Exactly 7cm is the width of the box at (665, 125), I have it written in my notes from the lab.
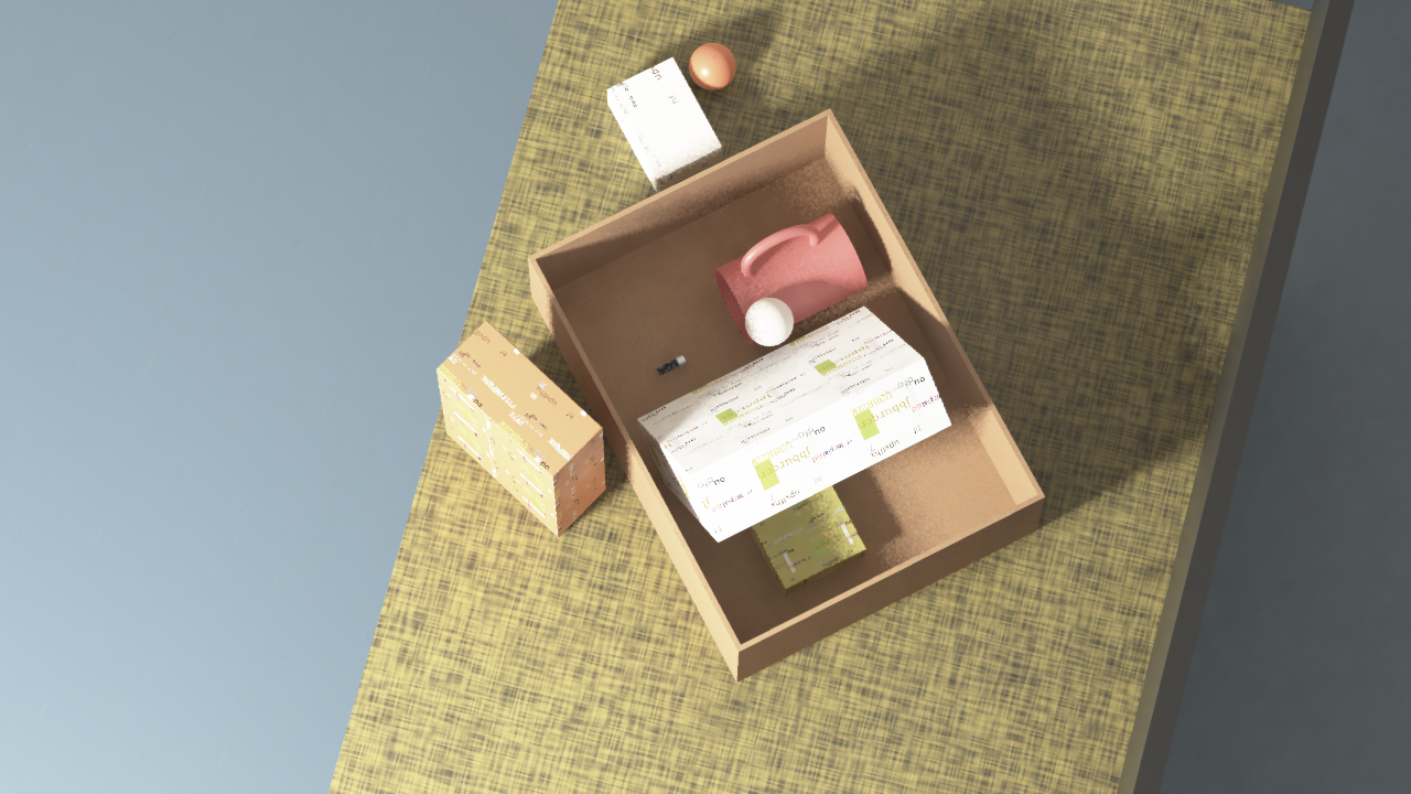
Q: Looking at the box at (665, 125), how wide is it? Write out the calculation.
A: Actual size ≈ 7.0 cm, as given
There's nothing to calculate: the width is 7.0 cm.
